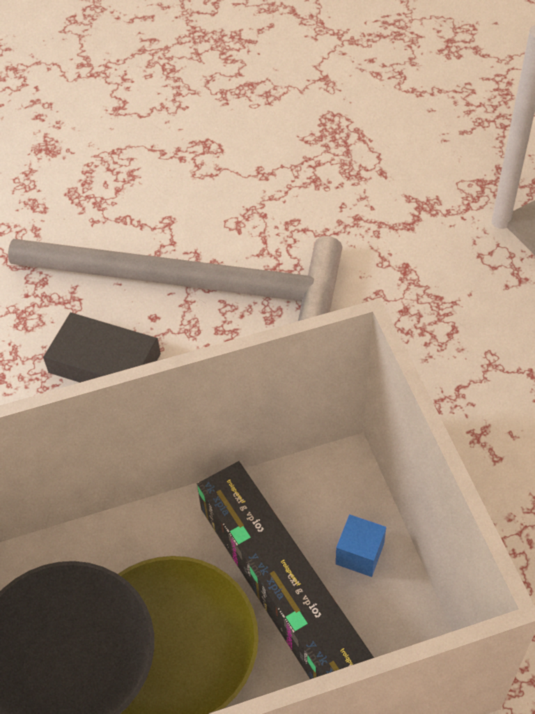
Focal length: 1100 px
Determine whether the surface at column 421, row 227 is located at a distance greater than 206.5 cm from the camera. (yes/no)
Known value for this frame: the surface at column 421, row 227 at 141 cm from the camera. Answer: No.
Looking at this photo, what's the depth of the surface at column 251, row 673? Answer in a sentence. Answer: Relative to the camera, the surface at column 251, row 673 sits at a depth of 107.5 cm.
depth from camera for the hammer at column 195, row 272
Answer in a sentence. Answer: Measured from the camera, the hammer at column 195, row 272 is 133.7 cm away.
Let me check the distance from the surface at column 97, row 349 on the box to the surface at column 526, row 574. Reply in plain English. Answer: Straight-line distance, the surface at column 97, row 349 on the box to the surface at column 526, row 574: 53.8 cm.
